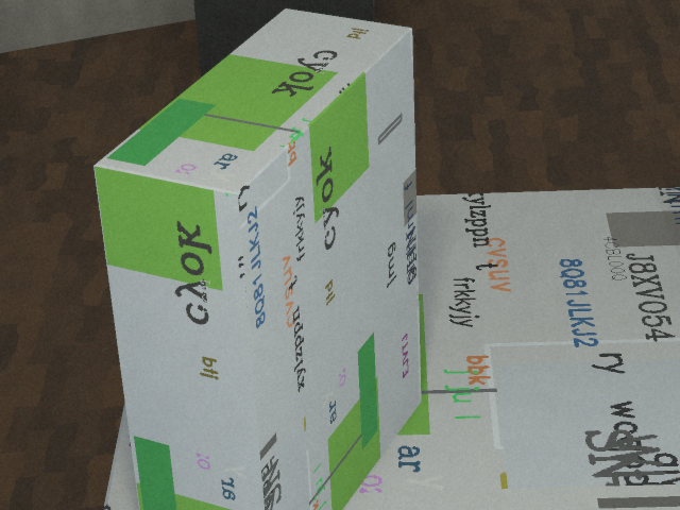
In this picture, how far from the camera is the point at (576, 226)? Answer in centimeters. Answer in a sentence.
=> The depth of the point at (576, 226) is 102.5 centimeters.
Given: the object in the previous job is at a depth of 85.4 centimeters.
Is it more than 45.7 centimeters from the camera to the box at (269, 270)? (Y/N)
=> Y.
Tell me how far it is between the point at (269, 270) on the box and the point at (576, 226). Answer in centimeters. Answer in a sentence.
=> A string stretched from the point at (269, 270) on the box to the point at (576, 226) would measure 37.6 centimeters.
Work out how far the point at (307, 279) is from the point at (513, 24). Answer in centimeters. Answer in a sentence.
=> The distance from the point at (307, 279) to the point at (513, 24) is 233.2 centimeters.
